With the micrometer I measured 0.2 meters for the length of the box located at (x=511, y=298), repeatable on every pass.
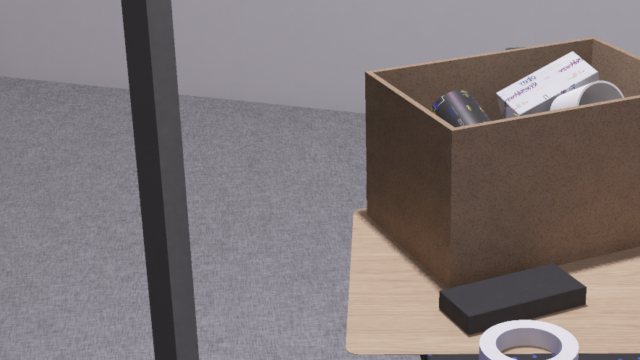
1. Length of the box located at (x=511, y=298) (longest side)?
It's 0.2 meters long.
